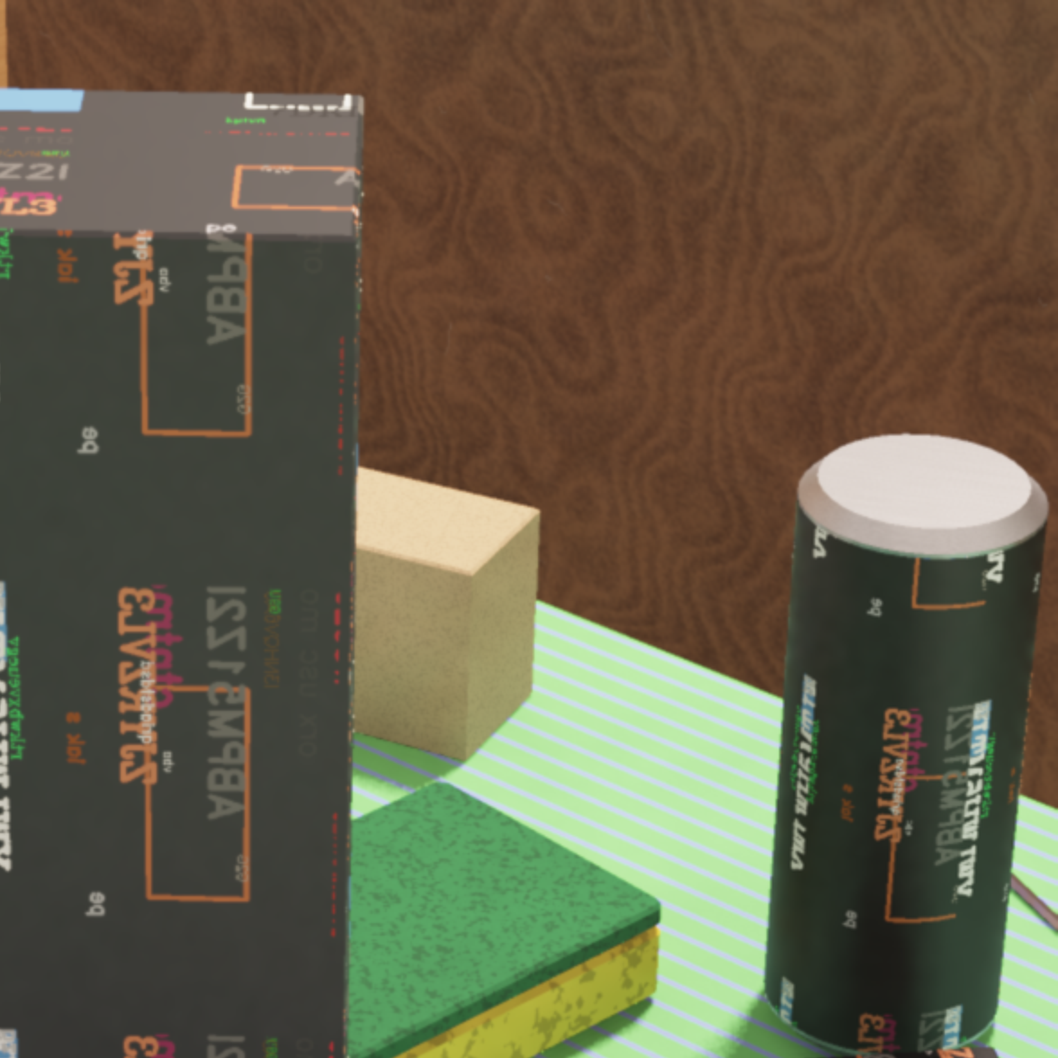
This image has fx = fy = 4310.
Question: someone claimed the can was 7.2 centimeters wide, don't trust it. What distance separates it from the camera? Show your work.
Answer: Actual size ≈ 5.2 cm
Edge pixels: (780, 736), (1022, 758)
Size in pixels = √((1022 - 780)² + (758 - 736)²) = 243 px
Distance from the camera = focal length × actual size / size in pixels = 4310 × 5.2 / 243 = 92.2 cm
